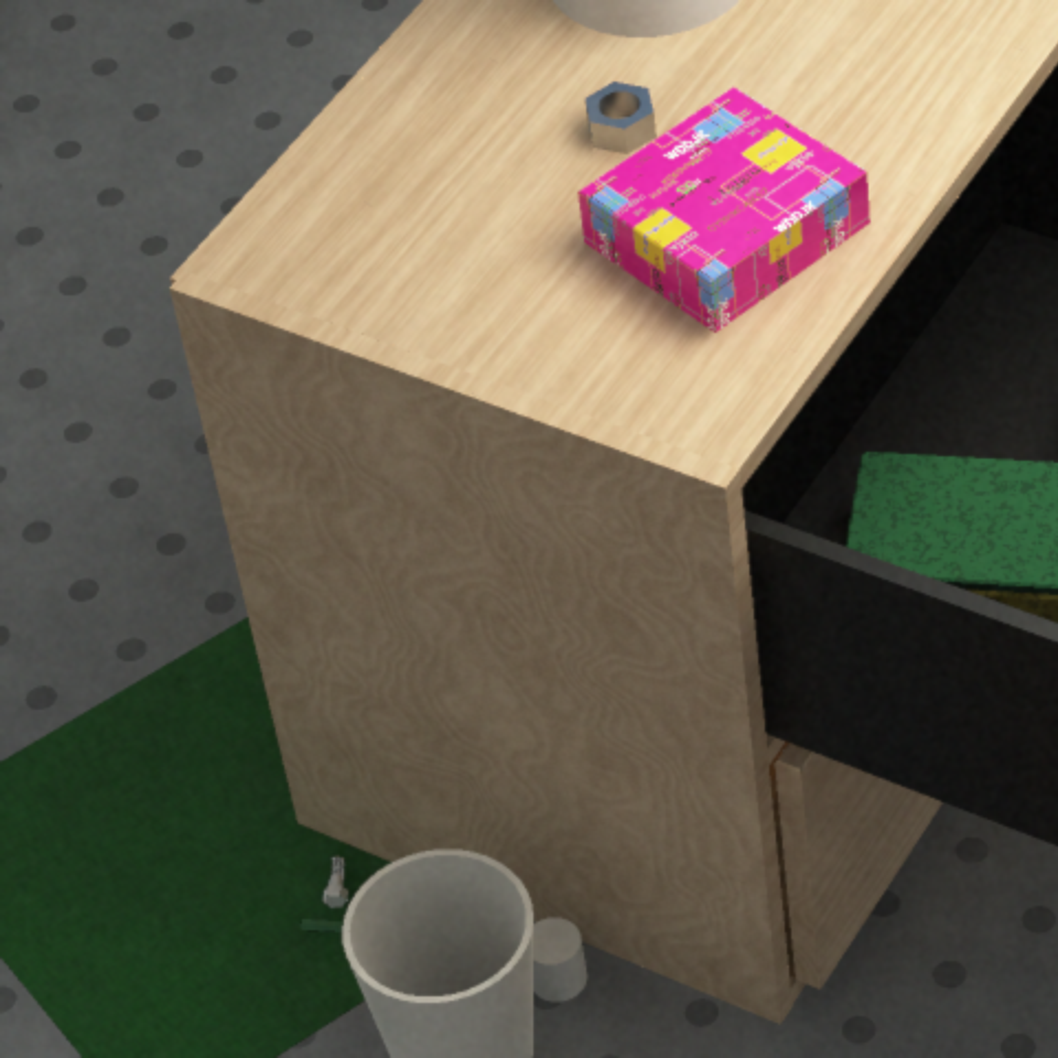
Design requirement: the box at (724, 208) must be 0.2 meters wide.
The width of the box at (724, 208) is 0.1 meters.
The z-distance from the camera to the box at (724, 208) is 1.5 meters.
